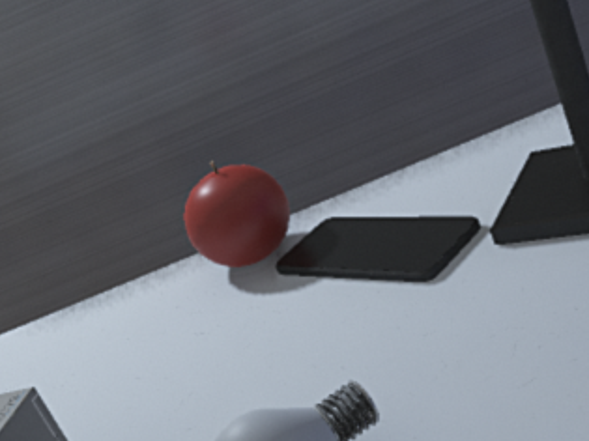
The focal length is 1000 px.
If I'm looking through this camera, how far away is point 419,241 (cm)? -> 68
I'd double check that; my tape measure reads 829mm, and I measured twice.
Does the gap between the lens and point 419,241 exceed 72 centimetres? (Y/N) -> Y
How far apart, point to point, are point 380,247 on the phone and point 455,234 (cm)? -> 6.8
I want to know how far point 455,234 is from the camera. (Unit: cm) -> 81.5
